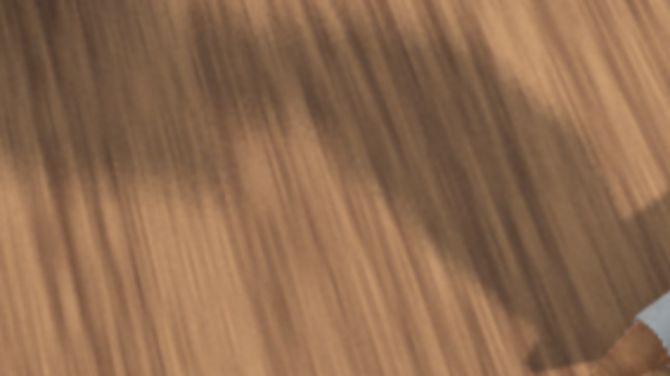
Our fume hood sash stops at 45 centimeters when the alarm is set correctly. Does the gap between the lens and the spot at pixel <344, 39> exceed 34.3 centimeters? no
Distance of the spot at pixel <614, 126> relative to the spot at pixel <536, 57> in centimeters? 1.8
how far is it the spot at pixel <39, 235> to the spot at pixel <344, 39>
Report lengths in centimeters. 6.3
